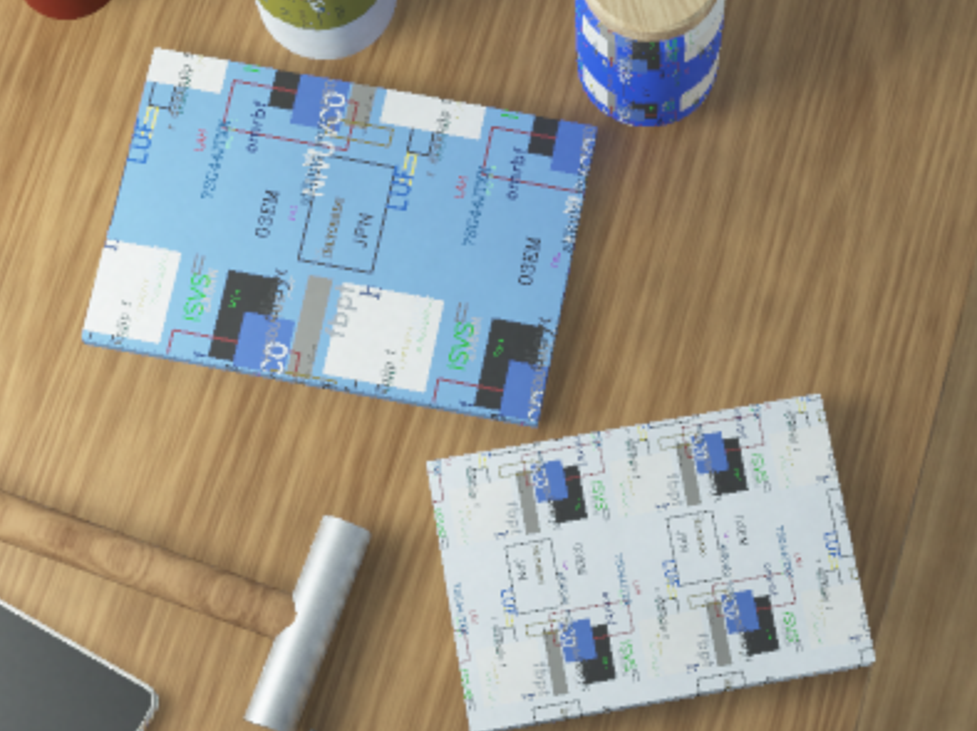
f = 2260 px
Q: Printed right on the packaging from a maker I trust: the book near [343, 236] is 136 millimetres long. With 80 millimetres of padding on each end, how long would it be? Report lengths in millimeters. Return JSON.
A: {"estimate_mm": 296}
